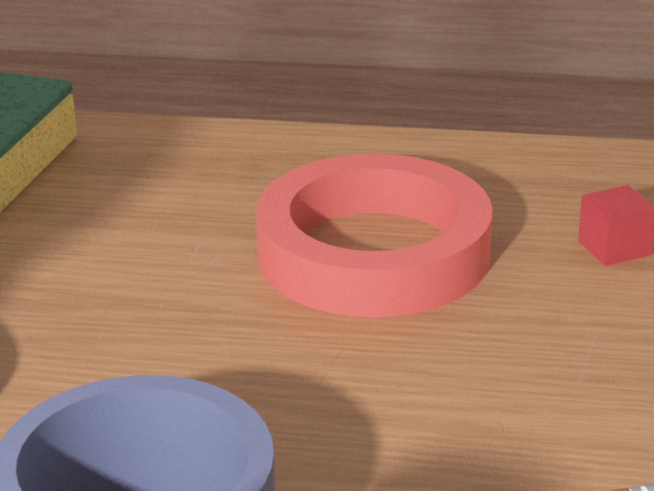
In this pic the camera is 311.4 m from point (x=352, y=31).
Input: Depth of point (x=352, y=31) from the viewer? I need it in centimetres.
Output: That 311.4 m doesn't fit this picture. I'd estimate 311.4 centimetres.
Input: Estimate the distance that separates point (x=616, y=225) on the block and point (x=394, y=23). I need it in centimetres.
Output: 242.1 centimetres
